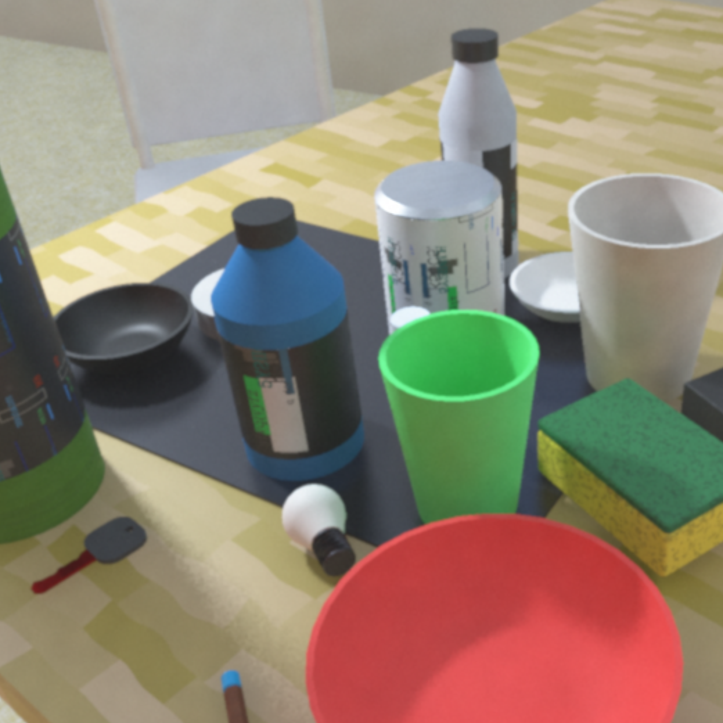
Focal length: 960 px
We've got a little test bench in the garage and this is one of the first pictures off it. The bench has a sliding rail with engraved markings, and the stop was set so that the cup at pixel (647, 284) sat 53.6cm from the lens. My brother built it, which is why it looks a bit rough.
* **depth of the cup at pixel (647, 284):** 53.6cm.
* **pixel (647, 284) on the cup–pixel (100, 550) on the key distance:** 34cm.
